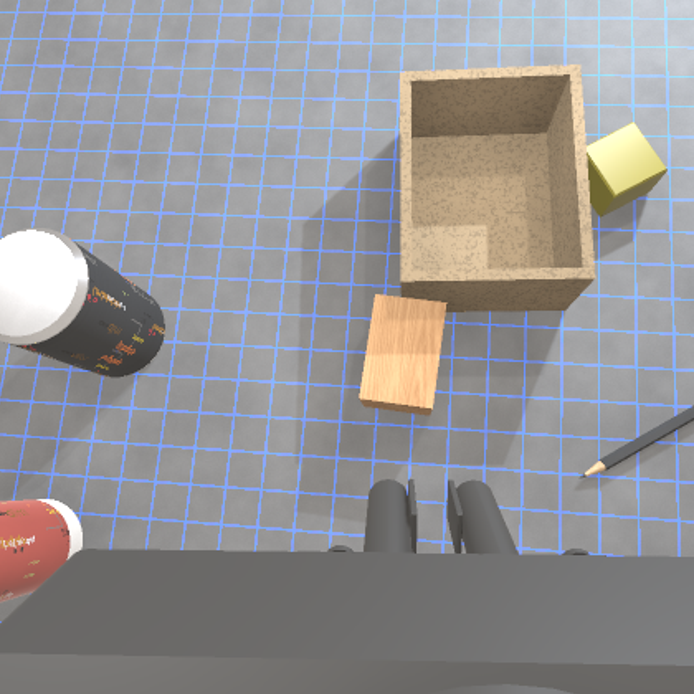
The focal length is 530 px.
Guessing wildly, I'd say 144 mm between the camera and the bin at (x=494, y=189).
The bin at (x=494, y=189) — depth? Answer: 424 mm
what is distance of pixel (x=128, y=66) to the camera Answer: 496 mm
